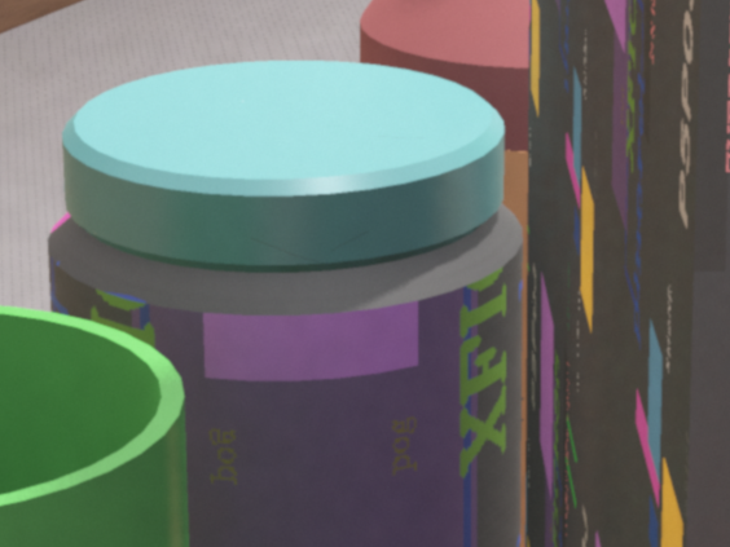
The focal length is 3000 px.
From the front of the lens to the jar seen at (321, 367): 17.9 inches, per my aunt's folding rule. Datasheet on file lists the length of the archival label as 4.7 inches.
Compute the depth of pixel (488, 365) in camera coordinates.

approximately 18.6 inches

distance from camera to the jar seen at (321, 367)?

17.9 inches

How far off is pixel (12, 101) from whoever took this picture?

approximately 158 inches

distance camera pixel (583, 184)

approximately 14 inches

